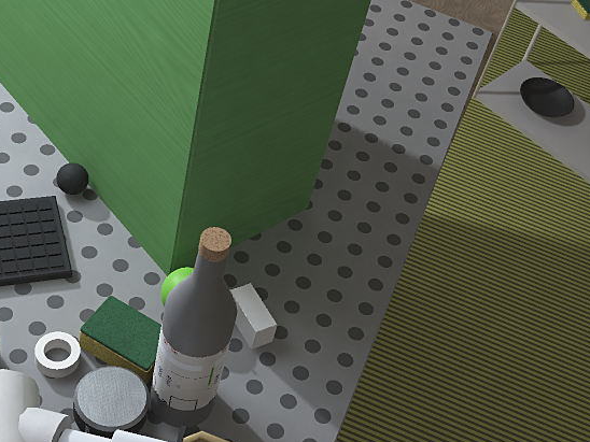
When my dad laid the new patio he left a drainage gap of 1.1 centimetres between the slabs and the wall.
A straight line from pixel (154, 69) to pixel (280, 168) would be 24.6 centimetres long.
